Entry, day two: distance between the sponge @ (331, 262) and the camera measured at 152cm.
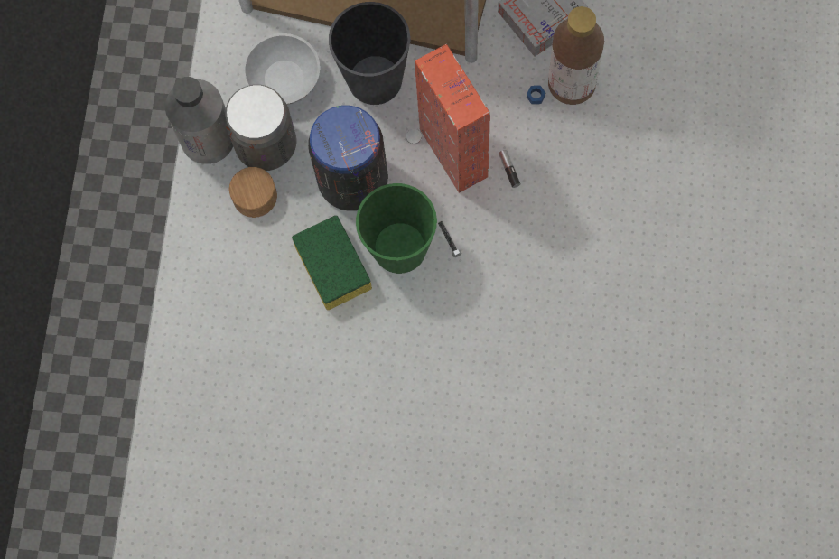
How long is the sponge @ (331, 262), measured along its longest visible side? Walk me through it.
Depth ~ 152.0 cm (as stated)
Edge pixels: (314, 226), (350, 299)
Apparent span = sqrt((350 - 314)**2 + (299 - 226)**2) = 81 px
Focal length ~ 1580 px
Physical span = depth * apparent span / focal length = 152.0 * 81 / 1580 = 7.8 cm
